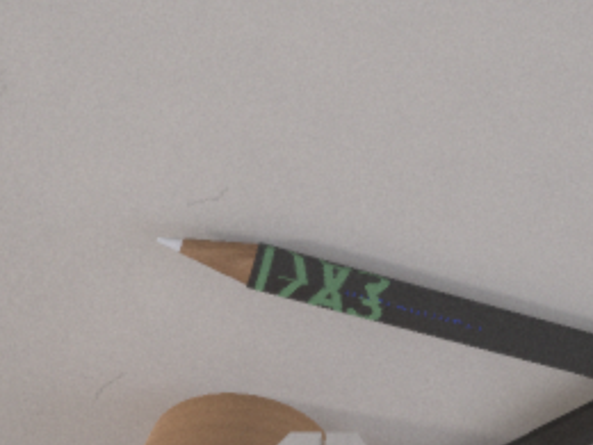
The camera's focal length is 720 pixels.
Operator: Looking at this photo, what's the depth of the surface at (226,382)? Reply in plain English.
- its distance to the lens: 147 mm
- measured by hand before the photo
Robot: I'll go with the given 147 mm.
